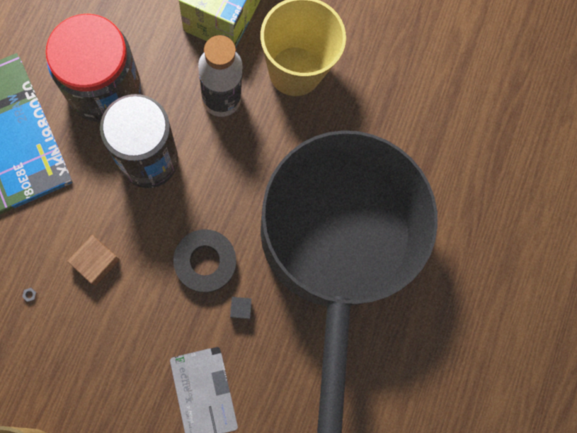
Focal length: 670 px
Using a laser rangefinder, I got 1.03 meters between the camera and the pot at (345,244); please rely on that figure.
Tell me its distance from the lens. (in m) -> 1.03
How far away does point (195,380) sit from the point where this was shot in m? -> 0.978
